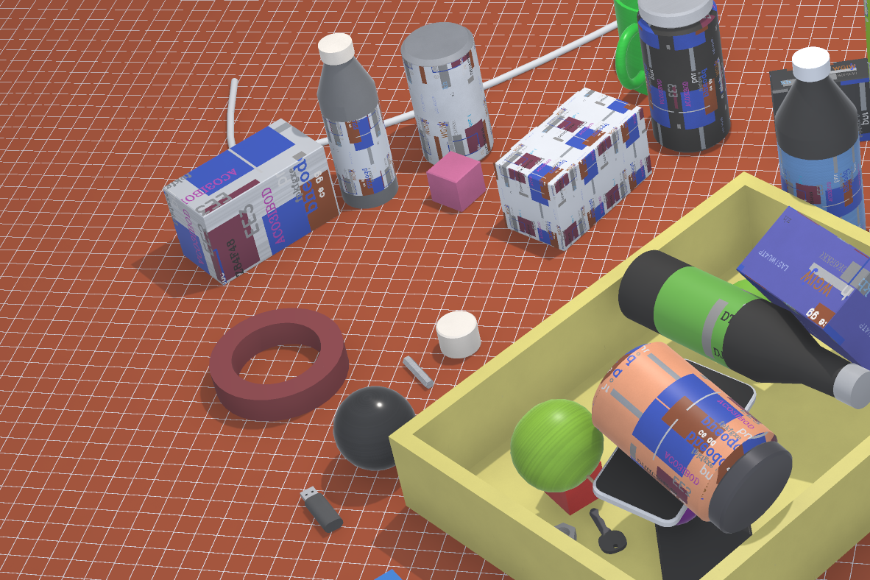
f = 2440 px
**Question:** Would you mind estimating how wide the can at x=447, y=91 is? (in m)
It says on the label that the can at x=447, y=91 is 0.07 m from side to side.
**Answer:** 0.07

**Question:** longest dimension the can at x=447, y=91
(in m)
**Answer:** 0.13

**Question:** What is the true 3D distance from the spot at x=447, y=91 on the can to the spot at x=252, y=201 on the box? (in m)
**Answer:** 0.21

